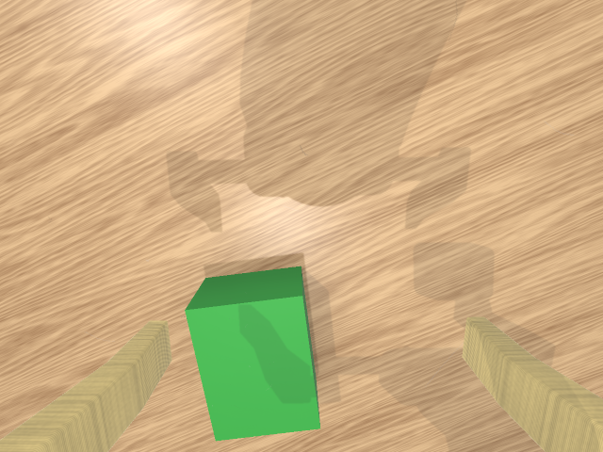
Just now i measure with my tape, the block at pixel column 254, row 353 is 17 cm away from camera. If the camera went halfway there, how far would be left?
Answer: 8.5 cm
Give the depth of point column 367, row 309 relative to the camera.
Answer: approximately 20.8 cm
